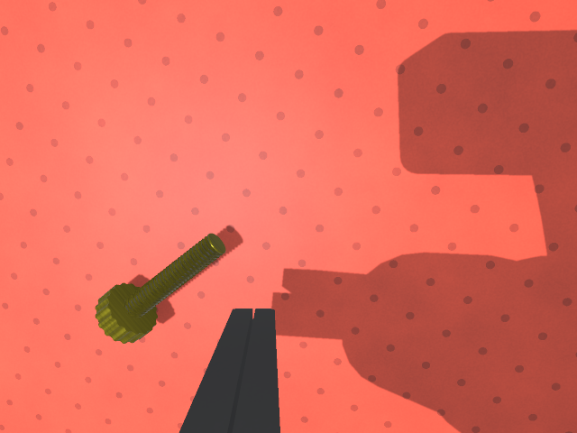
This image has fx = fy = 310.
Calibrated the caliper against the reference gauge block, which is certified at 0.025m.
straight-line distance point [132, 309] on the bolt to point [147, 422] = 0.069m
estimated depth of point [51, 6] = 0.124m
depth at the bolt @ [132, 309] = 0.125m
